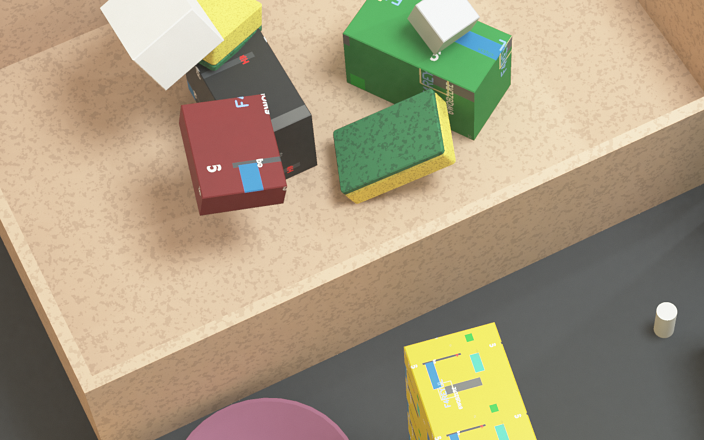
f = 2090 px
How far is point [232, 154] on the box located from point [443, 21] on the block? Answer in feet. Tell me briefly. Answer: It comes to 0.7 ft.
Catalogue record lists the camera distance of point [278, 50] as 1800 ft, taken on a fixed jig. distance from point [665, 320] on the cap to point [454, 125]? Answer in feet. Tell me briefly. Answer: Around 0.8 ft.
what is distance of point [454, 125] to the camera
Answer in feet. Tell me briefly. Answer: Its depth is about 5.8 ft.
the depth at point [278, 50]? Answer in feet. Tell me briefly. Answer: It looks closer to 6 ft, so I'd double-check that 1800 ft.
